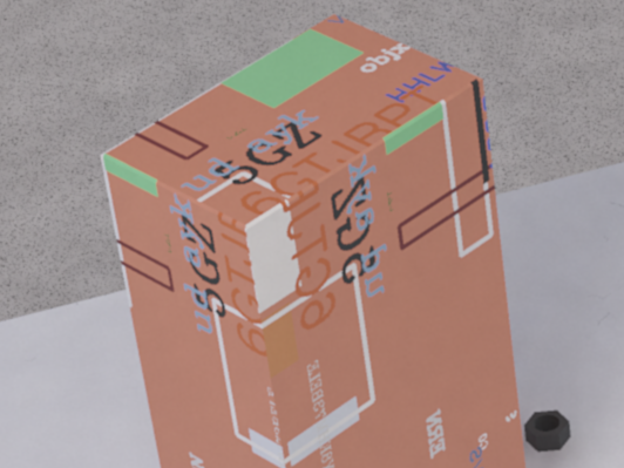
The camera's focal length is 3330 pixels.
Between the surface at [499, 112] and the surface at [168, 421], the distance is 185 centimeters.
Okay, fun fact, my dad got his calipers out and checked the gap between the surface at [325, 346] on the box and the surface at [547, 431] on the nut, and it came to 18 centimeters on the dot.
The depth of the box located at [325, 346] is 99 centimeters.
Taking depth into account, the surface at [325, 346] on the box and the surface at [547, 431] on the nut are 18 centimeters apart.
